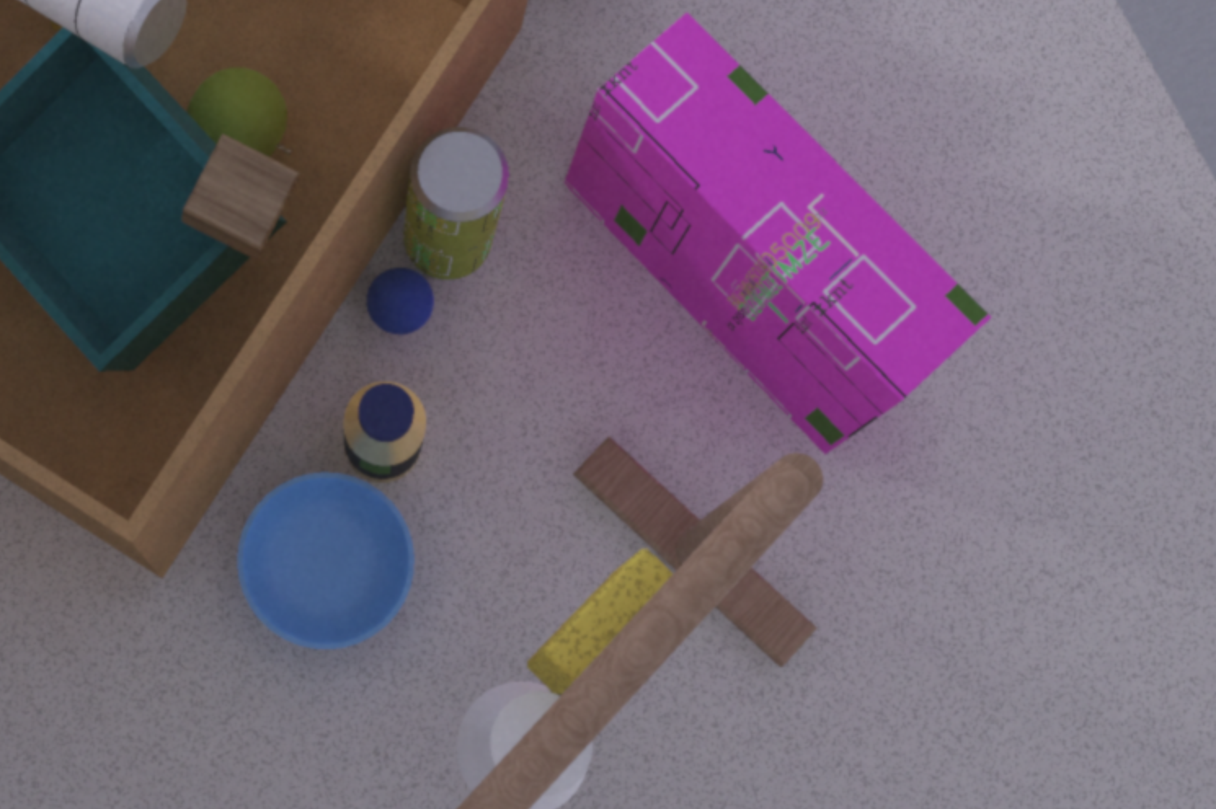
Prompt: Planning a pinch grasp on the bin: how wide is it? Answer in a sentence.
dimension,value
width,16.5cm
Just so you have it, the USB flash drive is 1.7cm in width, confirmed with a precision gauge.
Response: In reality, the bin is 16.5cm wide.

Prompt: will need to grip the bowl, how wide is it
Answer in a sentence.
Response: The bowl measures 10.1cm across.

